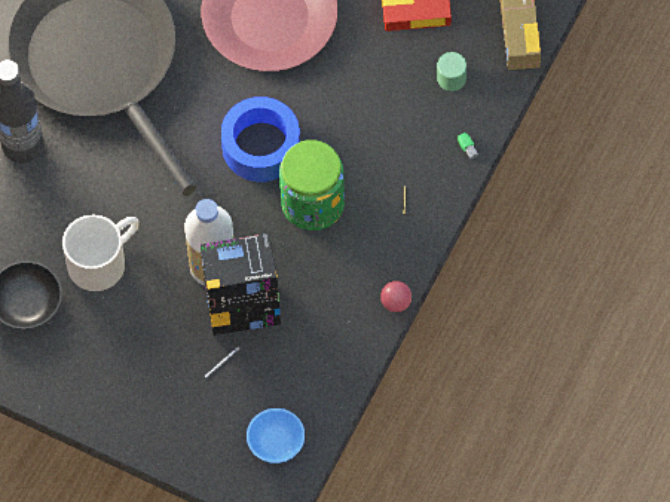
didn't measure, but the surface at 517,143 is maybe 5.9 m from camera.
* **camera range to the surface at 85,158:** 5.5 m
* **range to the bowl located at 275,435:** 5.3 m
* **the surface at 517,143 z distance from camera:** 6.2 m
